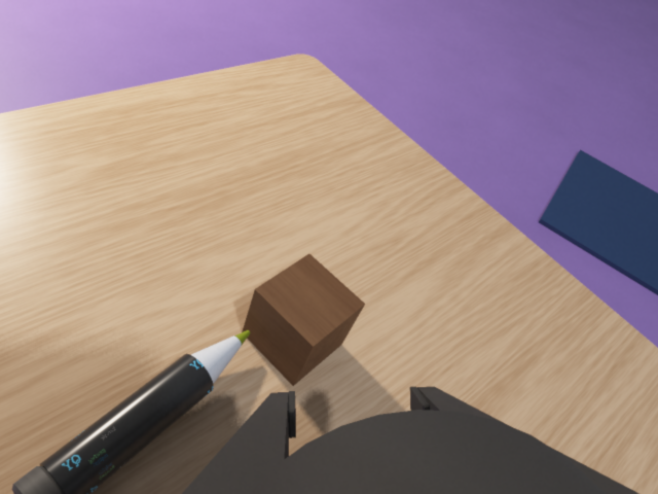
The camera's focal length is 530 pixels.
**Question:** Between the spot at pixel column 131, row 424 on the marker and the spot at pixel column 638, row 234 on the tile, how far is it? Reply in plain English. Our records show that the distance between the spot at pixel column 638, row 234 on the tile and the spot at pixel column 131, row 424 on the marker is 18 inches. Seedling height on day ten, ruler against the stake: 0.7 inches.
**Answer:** The direct distance between the spot at pixel column 638, row 234 on the tile and the spot at pixel column 131, row 424 on the marker works out to 18 inches.

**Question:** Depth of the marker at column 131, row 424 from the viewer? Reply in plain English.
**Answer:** Measured from the camera, the marker at column 131, row 424 is 9.4 inches away.

